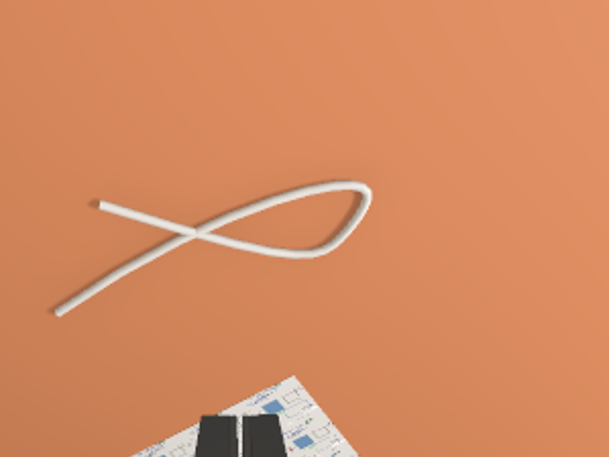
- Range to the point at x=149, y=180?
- 396 mm
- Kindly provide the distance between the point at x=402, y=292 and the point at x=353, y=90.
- 167 mm
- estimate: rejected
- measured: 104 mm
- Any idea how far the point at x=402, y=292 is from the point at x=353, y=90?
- 104 mm
